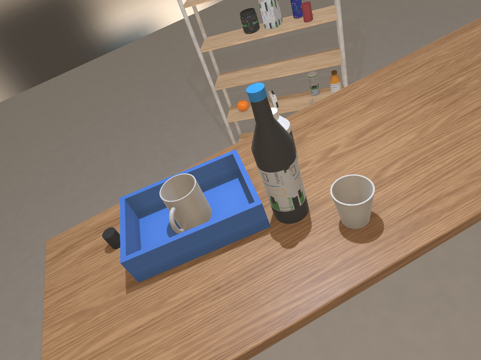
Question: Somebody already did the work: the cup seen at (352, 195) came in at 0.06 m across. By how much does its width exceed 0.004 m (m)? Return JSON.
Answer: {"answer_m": 0.056}

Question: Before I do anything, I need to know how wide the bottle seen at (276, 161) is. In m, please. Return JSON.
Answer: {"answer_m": 0.059}

